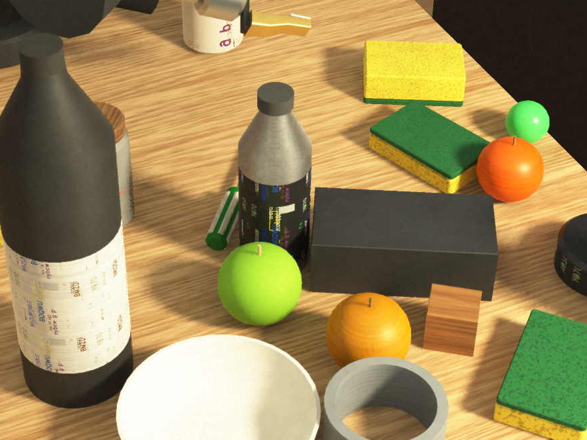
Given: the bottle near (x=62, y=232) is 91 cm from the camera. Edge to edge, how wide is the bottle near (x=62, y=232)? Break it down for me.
Distance from the camera: about 91.0 cm (given)
Endpoints: (1, 227), (120, 213)
Size in pixels = sqrt((120 - 1)^2 + (227 - 213)^2) = 120 px
Focal length: about 1310 px
Real size = distance from the camera * size in pixels / focal length = 91.0 * 120 / 1310 = 8.3 cm
